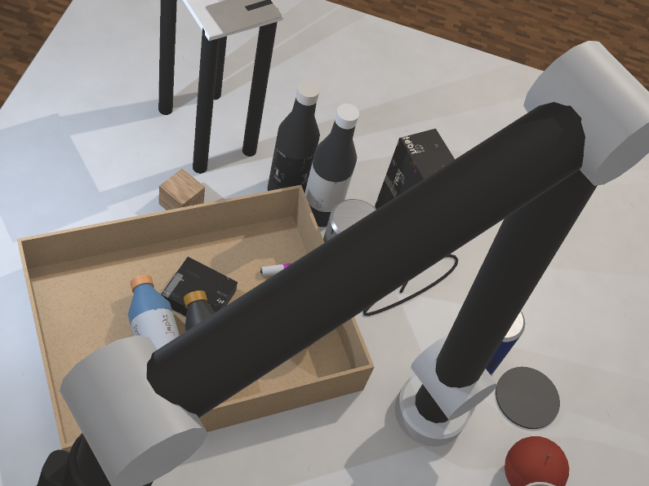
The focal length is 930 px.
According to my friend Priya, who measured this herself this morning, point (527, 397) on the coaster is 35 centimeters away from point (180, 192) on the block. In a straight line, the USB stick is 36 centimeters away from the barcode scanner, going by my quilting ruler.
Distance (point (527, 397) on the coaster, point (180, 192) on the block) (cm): 35
